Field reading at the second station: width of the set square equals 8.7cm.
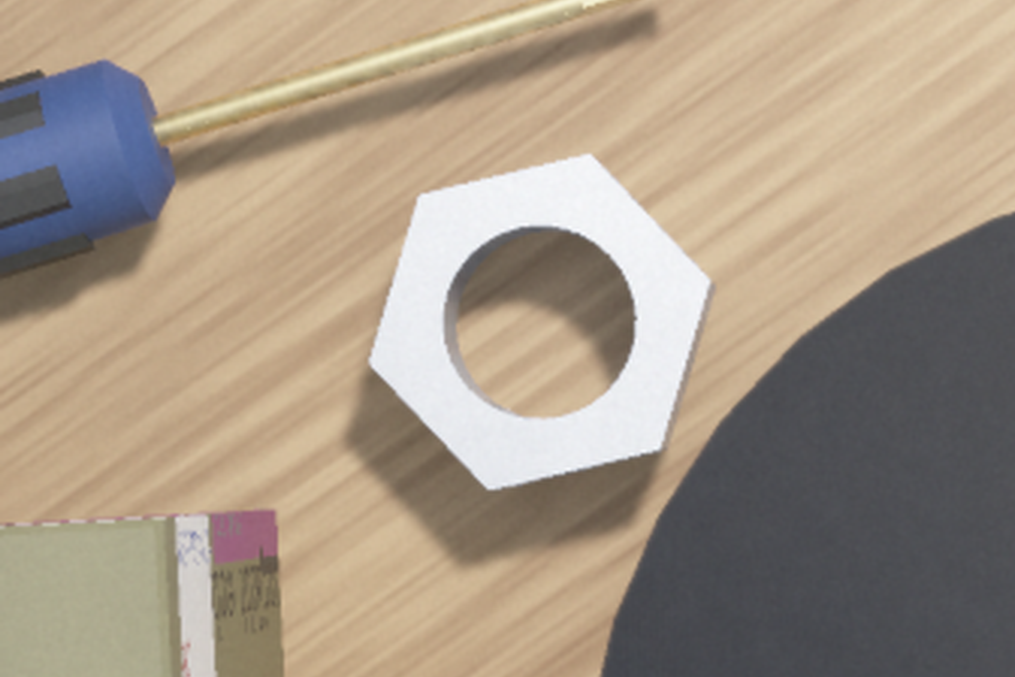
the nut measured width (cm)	3.7
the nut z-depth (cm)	59.9
